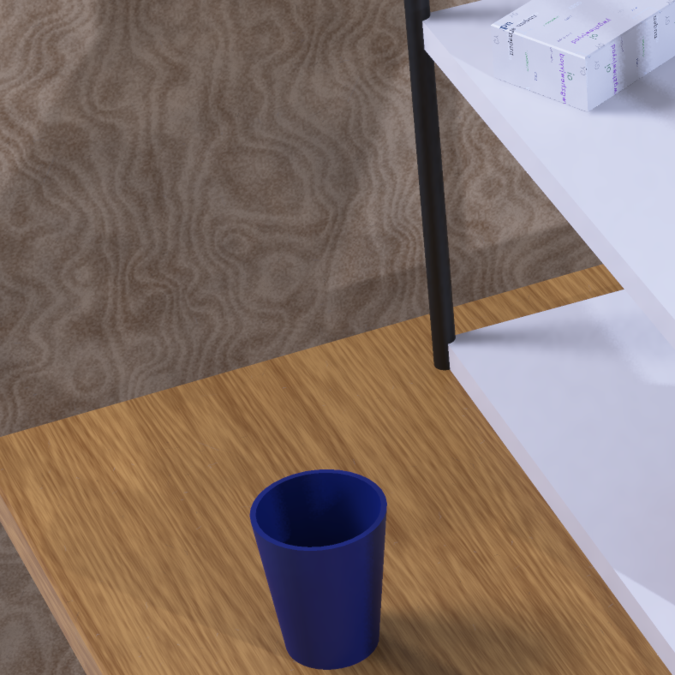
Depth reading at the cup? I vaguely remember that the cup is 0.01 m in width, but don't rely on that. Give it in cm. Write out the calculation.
Actual span ≈ 6.0 cm
Edge pixels: (268, 585), (383, 552)
Span in pixels = √((383 - 268)² + (585 - 552)²) = 120 px
Focal length ≈ 3550 px
Depth = focal length · actual span / span in pixels = 3550 · 6.0 / 120 = 177.5 cm
